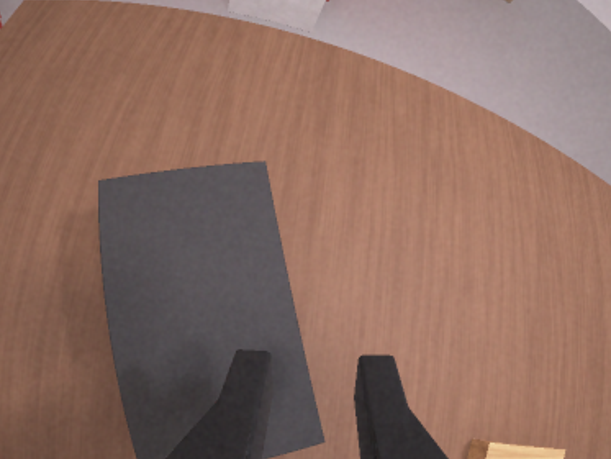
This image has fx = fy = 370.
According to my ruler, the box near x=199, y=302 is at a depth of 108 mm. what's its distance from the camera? 108 mm
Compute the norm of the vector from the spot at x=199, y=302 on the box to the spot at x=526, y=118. around 1546 mm
